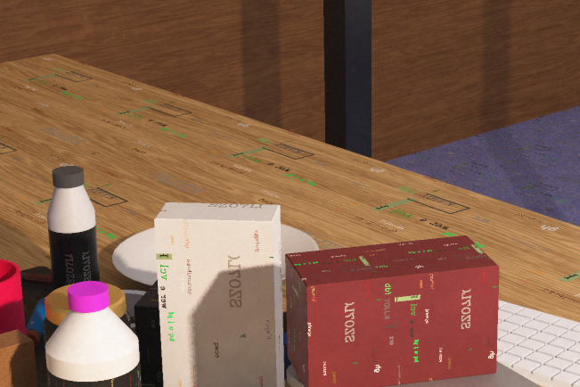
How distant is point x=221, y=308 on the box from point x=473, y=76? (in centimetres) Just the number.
395.6
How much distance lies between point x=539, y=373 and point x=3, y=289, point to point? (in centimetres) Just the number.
45.2
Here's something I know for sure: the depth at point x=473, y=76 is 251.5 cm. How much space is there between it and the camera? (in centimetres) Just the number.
251.5
